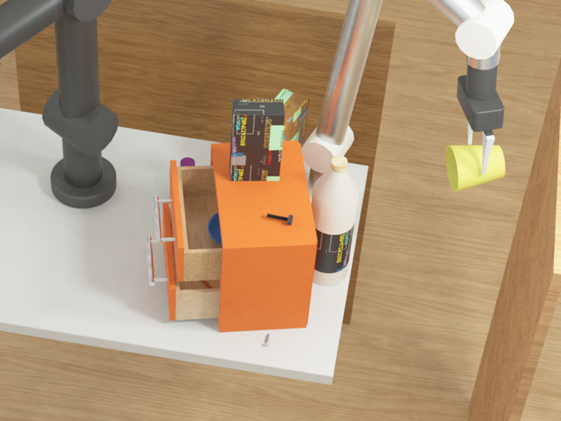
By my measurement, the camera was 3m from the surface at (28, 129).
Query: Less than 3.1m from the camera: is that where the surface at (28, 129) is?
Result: Yes
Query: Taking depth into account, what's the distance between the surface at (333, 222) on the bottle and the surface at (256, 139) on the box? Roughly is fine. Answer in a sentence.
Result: The straight-line distance between the surface at (333, 222) on the bottle and the surface at (256, 139) on the box is 0.2m.
